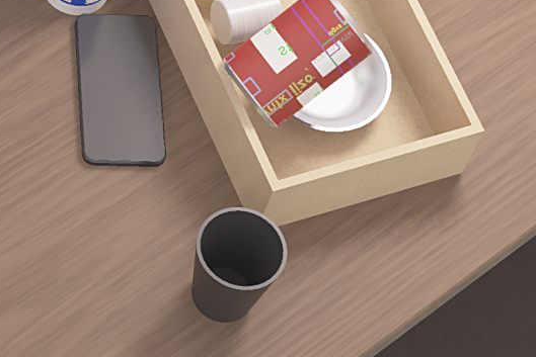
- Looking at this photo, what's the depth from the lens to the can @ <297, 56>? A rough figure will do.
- ~2.2 metres.
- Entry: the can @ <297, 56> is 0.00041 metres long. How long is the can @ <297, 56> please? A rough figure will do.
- It looks closer to 0.1 metres, so I'd double-check that 0.00041 metres.
